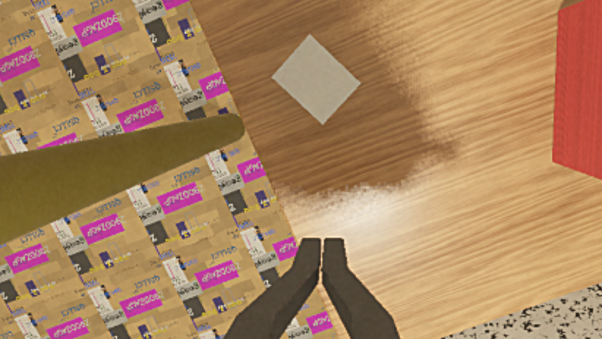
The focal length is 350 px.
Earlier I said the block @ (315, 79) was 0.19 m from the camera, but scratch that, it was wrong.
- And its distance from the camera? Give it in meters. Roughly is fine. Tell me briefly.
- Looks like 0.2 m.
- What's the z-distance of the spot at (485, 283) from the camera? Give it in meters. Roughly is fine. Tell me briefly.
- It's about 0.24 m away.
